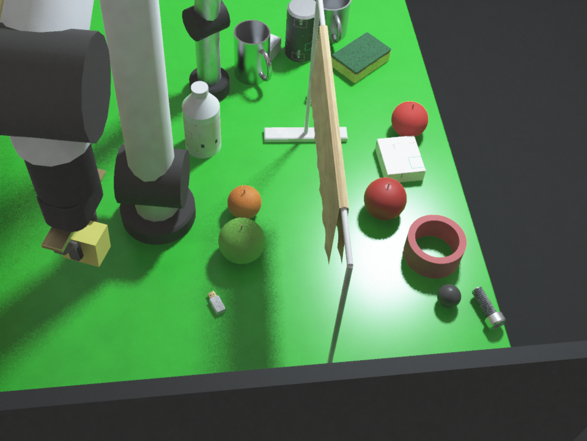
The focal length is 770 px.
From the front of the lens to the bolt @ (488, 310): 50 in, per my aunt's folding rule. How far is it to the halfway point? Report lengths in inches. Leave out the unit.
25
